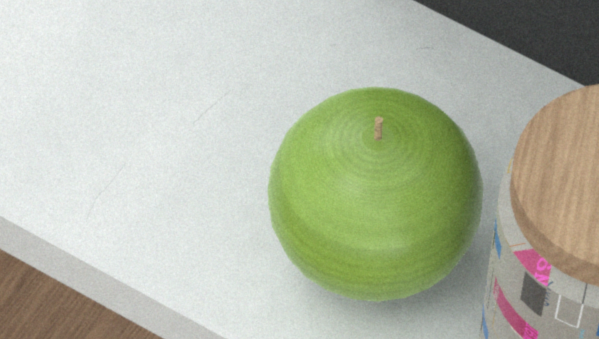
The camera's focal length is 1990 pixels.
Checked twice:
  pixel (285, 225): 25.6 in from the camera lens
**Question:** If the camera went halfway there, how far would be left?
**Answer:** 12.8 in

